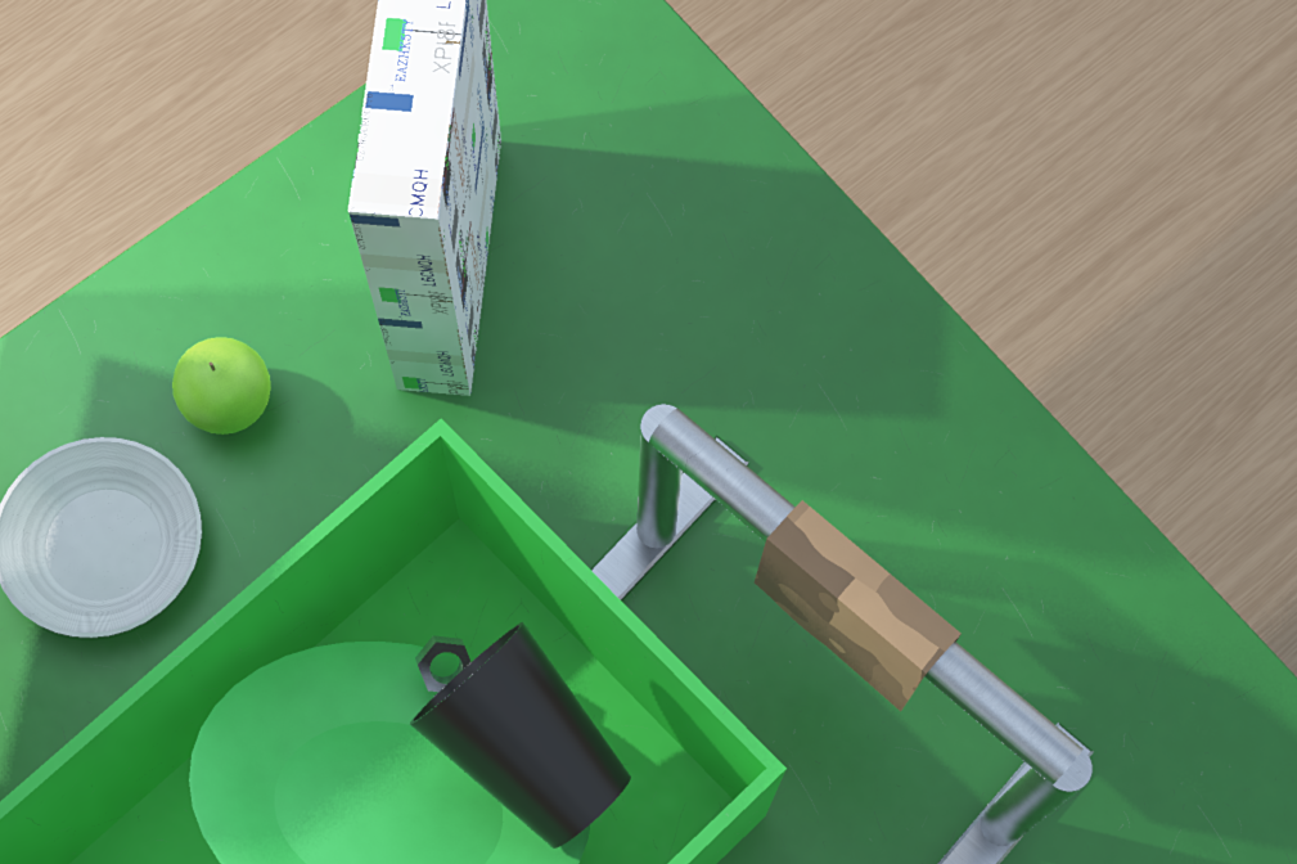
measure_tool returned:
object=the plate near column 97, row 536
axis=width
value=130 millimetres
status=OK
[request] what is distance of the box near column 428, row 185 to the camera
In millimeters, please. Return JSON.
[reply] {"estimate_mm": 1093}
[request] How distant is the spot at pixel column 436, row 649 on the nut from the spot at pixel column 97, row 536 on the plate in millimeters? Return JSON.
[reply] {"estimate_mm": 260}
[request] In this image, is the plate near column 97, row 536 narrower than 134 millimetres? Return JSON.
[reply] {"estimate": true}
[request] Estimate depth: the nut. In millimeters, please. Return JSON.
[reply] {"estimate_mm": 1193}
